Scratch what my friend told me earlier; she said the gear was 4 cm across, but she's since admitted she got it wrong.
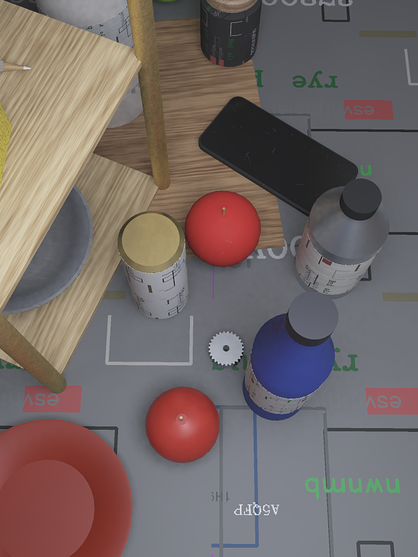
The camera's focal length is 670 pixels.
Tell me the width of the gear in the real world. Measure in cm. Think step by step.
Distance from the camera ≈ 61.2 cm
Endpoints: (208, 350), (243, 350)
Size in the image = 243 − 208 = 35 px
True size = distance from the camera × size in the image ÷ focal length = 61.2 × 35 ÷ 670 = 3.2 cm
